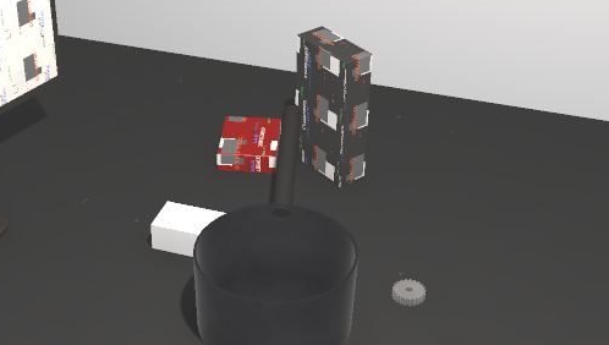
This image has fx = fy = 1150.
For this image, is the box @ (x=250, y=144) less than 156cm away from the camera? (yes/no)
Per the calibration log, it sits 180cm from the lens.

No

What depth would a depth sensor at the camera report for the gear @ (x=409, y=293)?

~154cm

